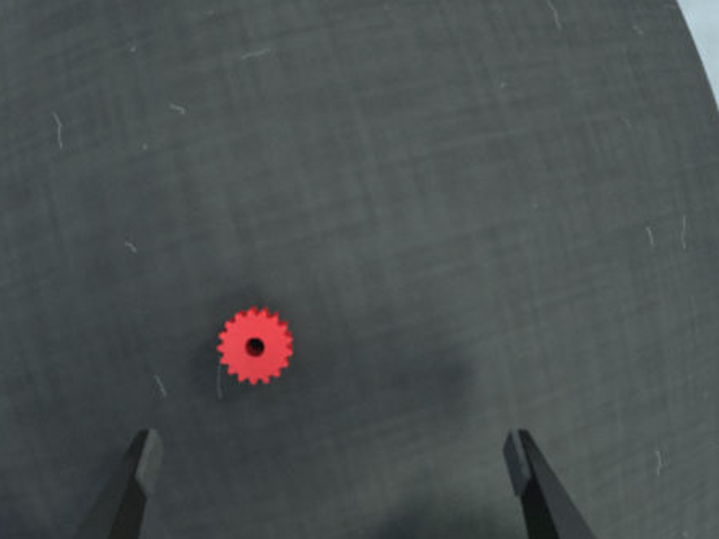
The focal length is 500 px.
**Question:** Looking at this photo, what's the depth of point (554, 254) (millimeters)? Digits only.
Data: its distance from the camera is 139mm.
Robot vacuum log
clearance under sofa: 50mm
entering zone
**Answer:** 139

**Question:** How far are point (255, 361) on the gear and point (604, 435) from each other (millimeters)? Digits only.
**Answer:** 112

